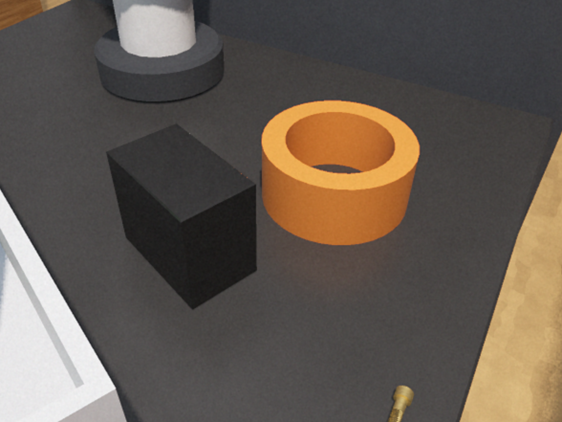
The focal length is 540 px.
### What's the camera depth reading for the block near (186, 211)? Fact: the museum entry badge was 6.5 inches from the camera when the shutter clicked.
roughly 11.1 inches

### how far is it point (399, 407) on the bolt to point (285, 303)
roughly 3.6 inches

